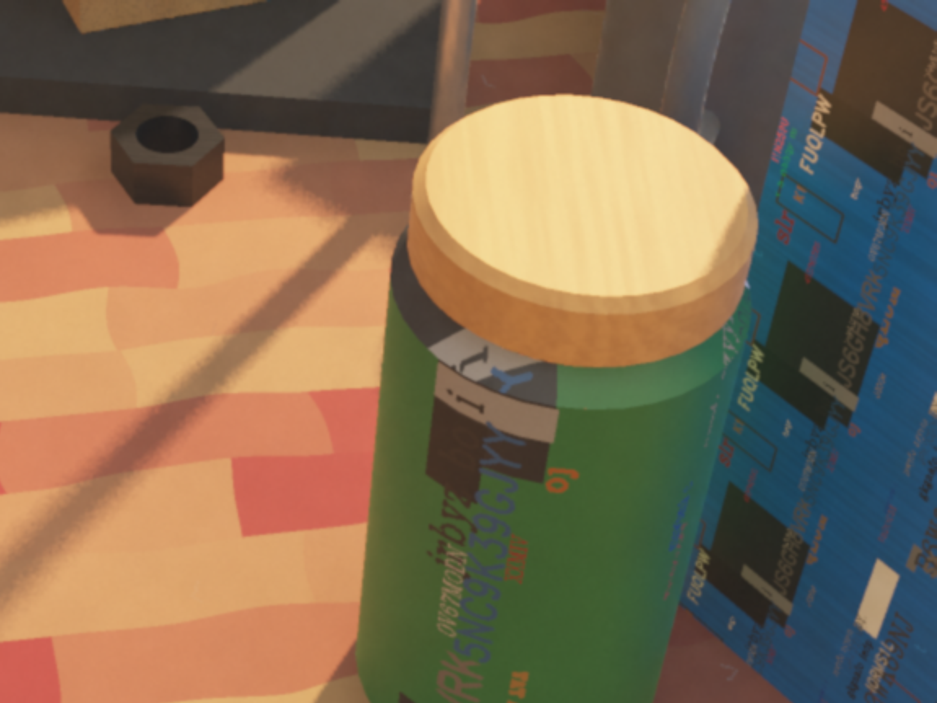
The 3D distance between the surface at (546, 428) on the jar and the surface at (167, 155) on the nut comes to 217 millimetres.
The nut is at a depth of 511 millimetres.
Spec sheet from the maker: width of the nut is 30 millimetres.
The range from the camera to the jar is 335 millimetres.
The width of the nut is 30 millimetres.
